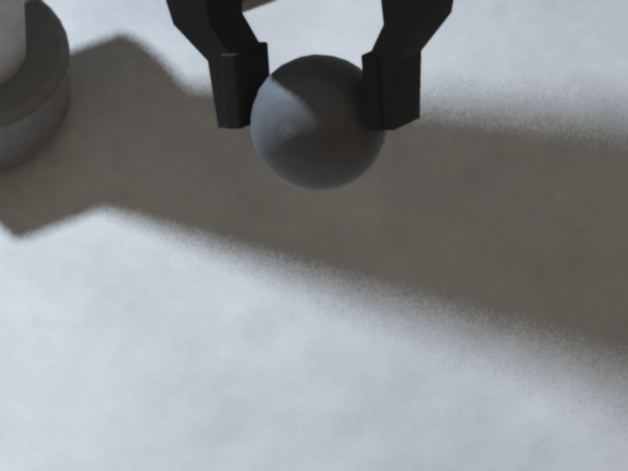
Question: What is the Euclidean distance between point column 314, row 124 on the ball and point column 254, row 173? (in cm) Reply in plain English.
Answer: The distance from point column 314, row 124 on the ball to point column 254, row 173 is 40.4 cm.

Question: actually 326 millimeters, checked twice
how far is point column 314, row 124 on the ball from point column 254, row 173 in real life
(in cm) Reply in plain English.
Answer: The straight-line distance between point column 314, row 124 on the ball and point column 254, row 173 is 32.6 cm.

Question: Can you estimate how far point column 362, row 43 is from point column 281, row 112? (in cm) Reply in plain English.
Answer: From point column 281, row 112 to point column 362, row 43 it is 36.2 cm.

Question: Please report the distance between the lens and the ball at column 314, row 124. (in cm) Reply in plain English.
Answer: Seen from the camera, the ball at column 314, row 124 lies at a depth of 90.5 cm.

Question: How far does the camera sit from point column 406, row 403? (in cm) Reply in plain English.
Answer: The z-distance from the camera to point column 406, row 403 is 117.5 cm.

